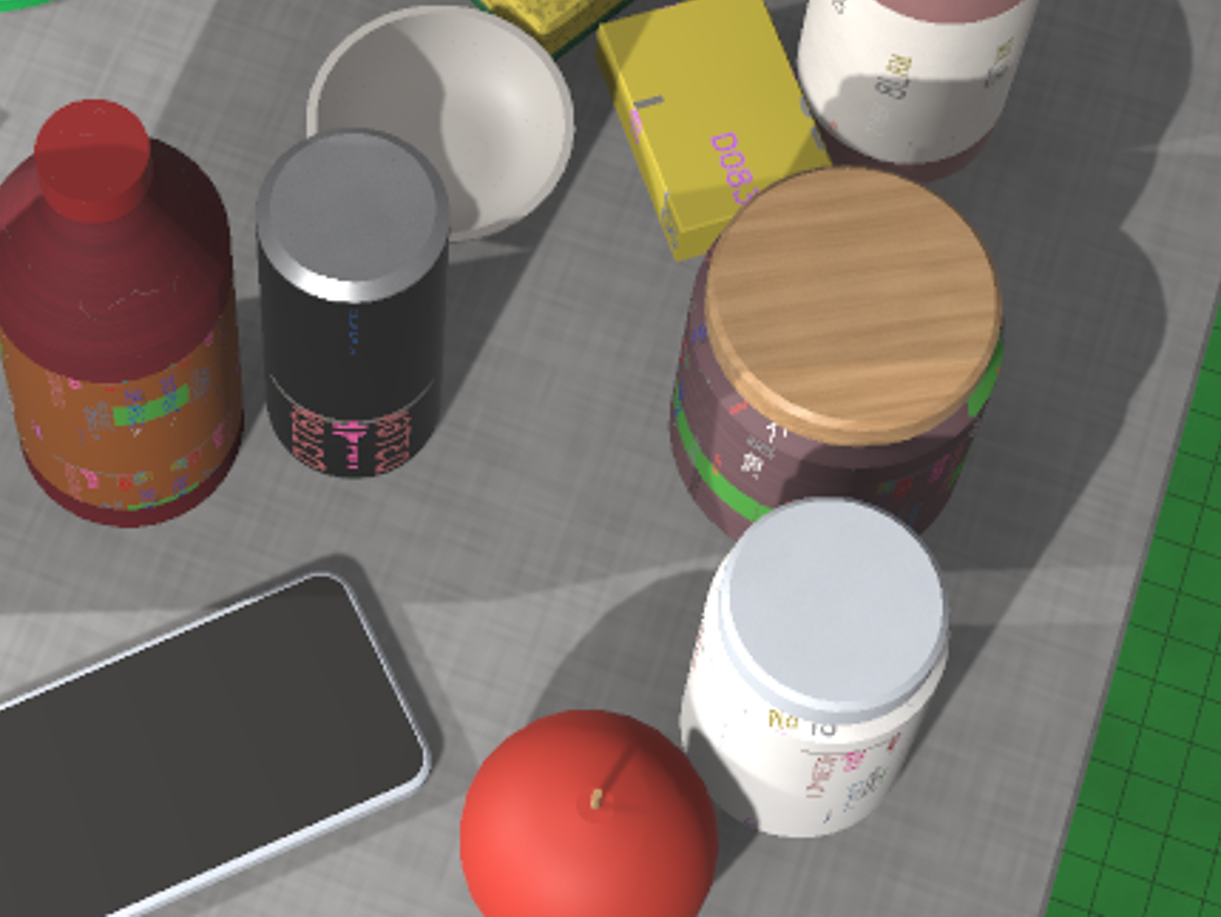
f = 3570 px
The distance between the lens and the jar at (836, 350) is 97.9 cm.
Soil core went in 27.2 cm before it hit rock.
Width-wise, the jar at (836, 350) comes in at 8.6 cm.
